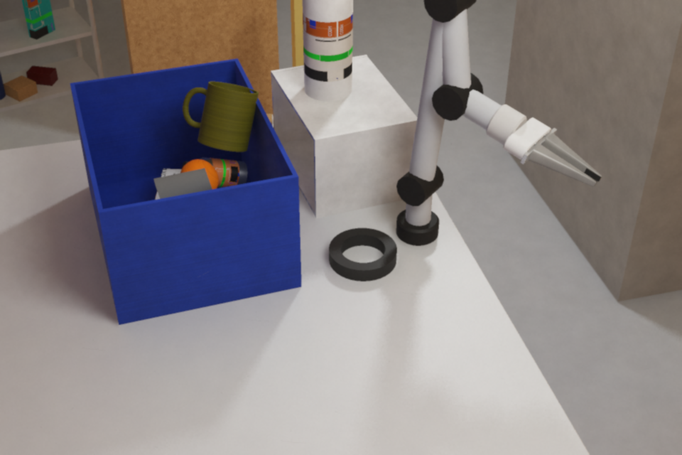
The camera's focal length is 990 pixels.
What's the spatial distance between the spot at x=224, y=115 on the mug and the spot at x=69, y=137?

1.9m or so.

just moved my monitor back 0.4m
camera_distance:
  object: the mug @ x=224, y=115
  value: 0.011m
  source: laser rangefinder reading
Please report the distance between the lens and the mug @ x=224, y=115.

Roughly 1.7m. The 0.011m figure must have the wrong number or unit.

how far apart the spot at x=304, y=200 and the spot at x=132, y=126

0.3m or so.

